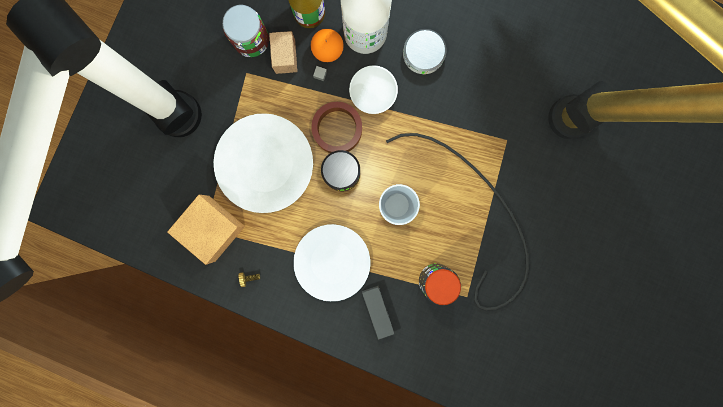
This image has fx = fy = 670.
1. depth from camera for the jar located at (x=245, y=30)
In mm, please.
1232
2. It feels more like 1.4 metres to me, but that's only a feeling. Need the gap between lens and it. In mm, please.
1232
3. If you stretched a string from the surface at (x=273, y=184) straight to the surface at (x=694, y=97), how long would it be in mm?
783
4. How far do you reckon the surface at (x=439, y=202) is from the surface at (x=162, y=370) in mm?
661
